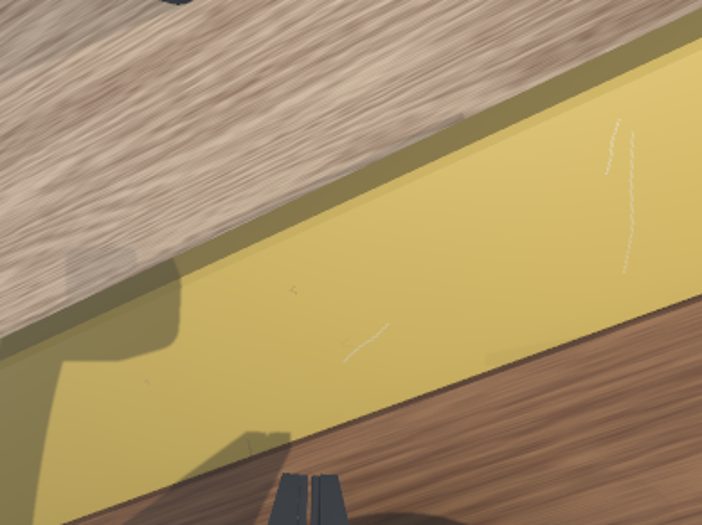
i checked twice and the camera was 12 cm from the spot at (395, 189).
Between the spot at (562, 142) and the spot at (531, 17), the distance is 74 cm.
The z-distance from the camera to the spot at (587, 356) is 15 cm.
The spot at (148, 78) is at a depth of 71 cm.
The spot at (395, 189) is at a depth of 12 cm.
